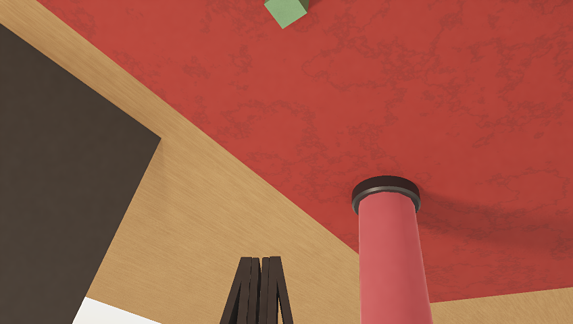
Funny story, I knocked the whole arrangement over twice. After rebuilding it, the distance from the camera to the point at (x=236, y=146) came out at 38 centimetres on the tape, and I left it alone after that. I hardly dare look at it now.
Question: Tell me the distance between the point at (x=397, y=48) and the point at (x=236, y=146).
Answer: 19.4 centimetres.

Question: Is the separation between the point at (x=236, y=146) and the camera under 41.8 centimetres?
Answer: Yep.

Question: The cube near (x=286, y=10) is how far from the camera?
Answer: 23.4 centimetres.

